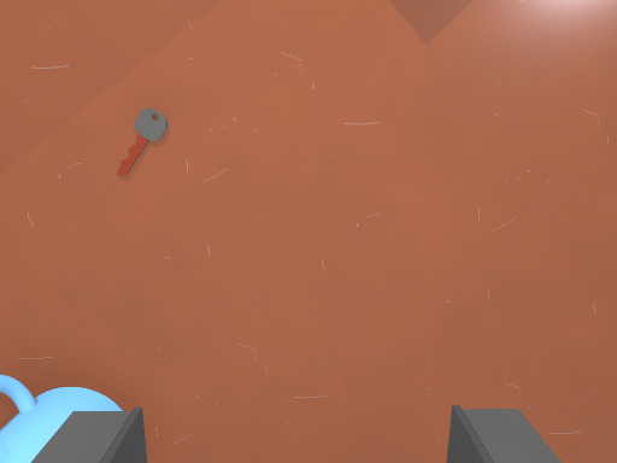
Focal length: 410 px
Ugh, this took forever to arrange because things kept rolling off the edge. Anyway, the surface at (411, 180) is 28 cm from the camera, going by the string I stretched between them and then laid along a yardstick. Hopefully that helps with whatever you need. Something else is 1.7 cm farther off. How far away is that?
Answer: That would be 29.7 cm.
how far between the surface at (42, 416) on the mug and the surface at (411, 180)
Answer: 29.4 cm
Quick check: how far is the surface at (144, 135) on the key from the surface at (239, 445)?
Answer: Straight line: 24.1 cm.
